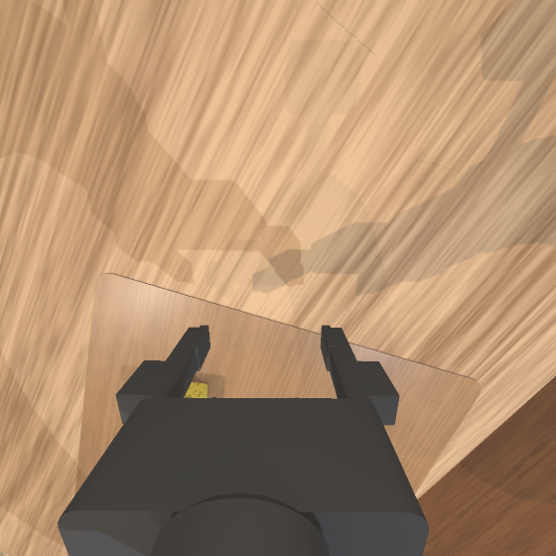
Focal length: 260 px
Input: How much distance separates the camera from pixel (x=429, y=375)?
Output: roughly 244 millimetres
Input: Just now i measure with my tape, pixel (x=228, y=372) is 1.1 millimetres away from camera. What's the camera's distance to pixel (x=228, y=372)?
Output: It looks closer to 252 millimetres, so I'd double-check that 1.1 millimetres.
